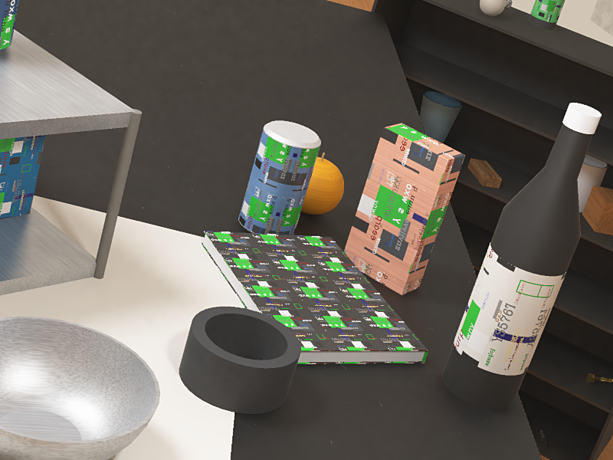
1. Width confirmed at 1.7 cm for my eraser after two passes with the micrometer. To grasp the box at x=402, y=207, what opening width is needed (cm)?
For the box at x=402, y=207, the width is 9 cm.
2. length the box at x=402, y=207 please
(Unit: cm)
The longest visible dimension of the box at x=402, y=207 is 17 cm.
